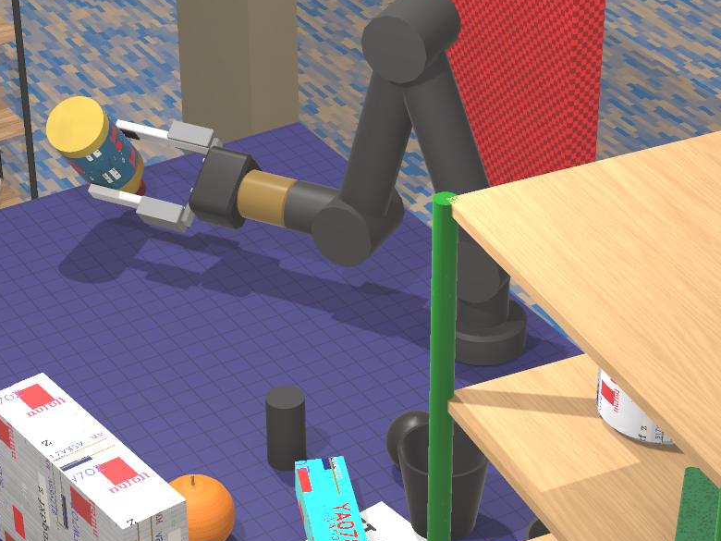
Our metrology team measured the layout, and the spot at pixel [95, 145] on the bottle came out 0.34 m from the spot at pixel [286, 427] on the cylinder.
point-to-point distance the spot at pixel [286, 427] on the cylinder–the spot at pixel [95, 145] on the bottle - 0.34 m
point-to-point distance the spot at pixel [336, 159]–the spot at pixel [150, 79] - 1.33 m
